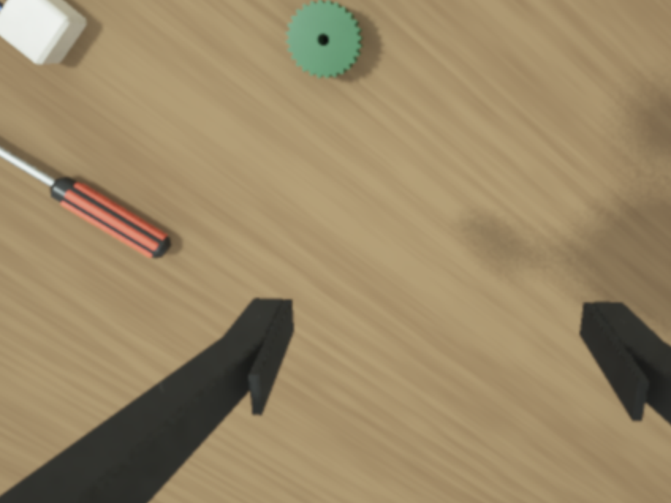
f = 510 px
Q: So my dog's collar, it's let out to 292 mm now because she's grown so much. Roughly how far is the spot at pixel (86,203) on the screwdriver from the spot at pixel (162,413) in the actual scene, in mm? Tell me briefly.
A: It comes to 233 mm.
